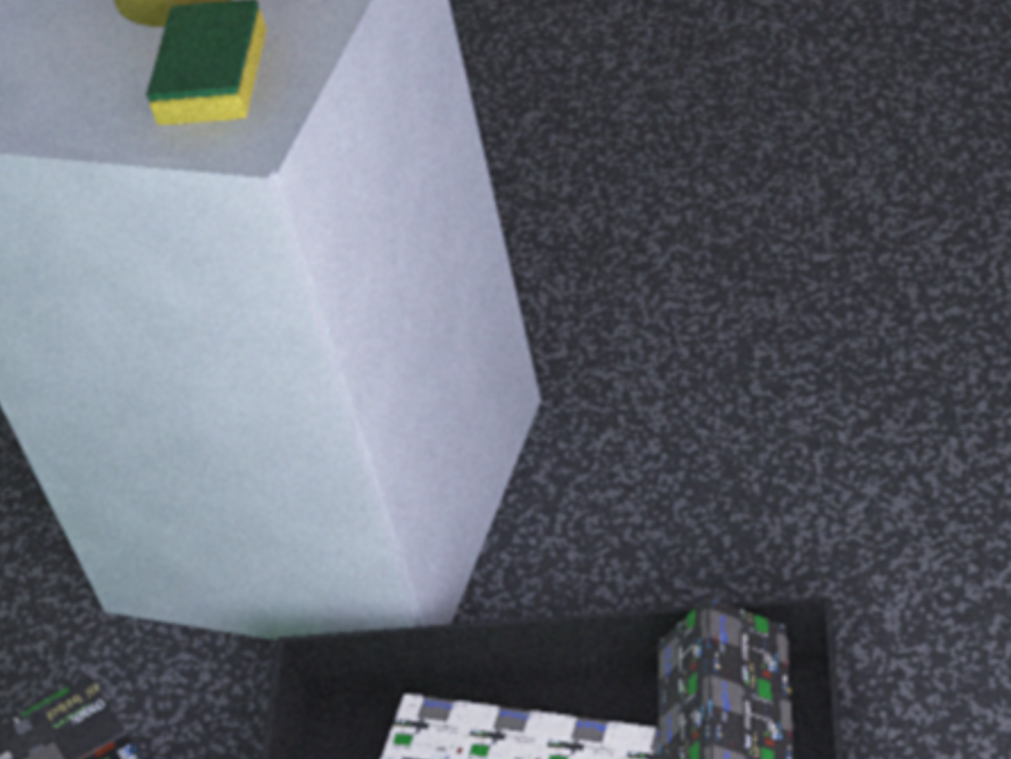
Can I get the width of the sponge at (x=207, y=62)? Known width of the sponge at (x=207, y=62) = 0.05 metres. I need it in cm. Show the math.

True span ≈ 5.0 cm (from the question)
There's nothing to calculate: the width is 5.0 cm.
